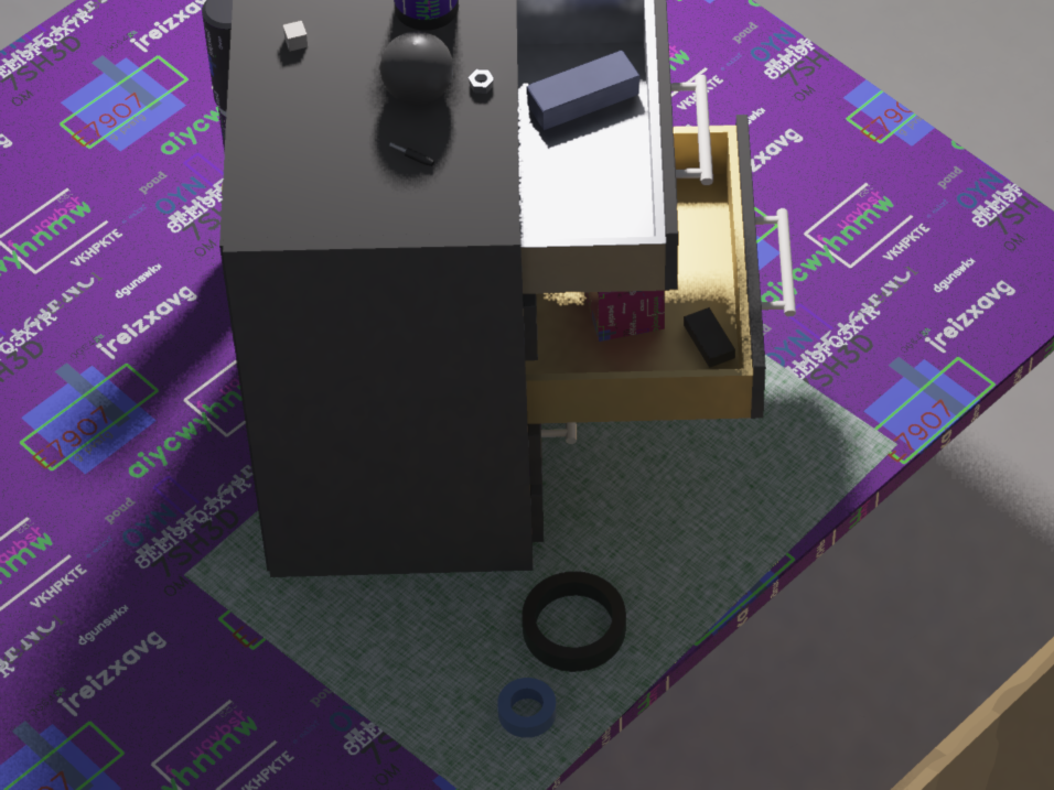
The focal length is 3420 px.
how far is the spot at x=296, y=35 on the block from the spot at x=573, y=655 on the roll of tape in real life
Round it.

0.7 m

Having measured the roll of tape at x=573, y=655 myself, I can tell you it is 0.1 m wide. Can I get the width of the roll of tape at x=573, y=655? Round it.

0.1 m

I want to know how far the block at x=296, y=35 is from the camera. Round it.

3.1 m

